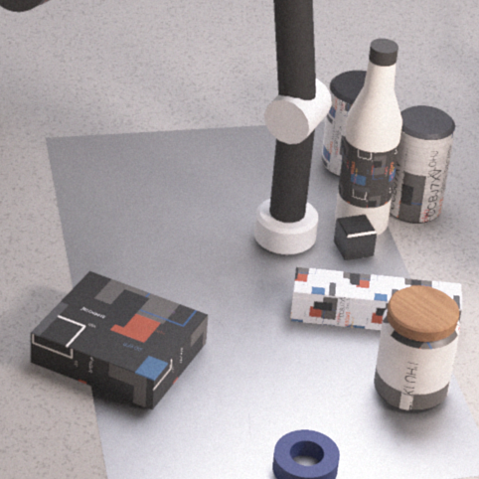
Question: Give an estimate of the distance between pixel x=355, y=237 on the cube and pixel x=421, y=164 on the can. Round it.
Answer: Around 0.1 metres.

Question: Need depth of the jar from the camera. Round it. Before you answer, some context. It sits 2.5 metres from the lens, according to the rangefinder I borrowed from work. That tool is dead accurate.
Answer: 2.5 metres.

